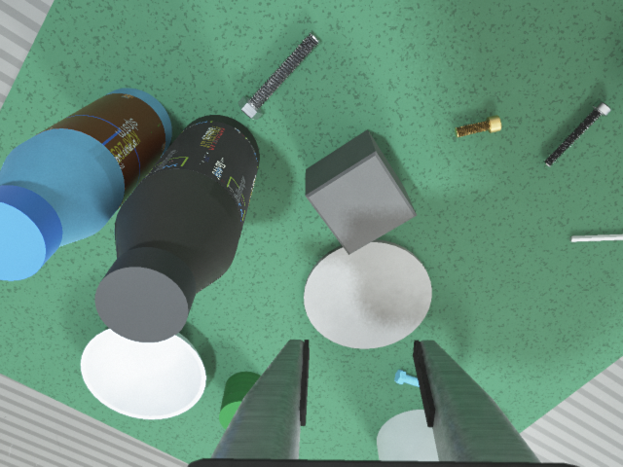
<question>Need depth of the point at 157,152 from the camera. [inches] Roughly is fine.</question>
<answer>11 inches</answer>
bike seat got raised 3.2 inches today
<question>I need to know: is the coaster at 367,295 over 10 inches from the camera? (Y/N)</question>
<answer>Y</answer>
